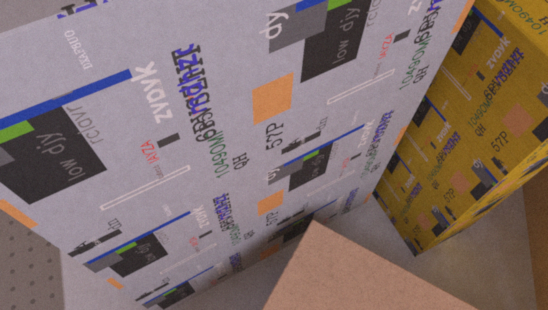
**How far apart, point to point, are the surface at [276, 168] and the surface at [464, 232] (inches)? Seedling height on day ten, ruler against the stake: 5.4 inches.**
Approximately 9.4 inches.

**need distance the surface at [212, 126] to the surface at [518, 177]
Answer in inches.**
7.9 inches

